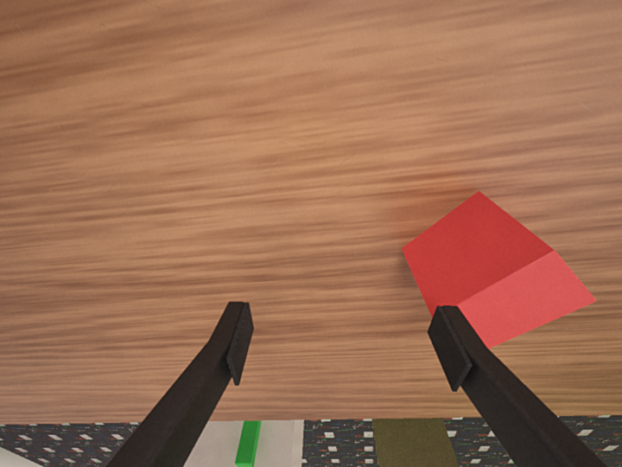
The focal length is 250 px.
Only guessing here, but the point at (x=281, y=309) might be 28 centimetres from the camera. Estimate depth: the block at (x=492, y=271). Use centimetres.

around 13 centimetres

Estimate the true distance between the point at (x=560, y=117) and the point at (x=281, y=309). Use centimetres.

around 24.3 centimetres

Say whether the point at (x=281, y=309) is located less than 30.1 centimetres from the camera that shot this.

yes

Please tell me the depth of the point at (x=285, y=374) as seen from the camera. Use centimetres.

around 30.9 centimetres

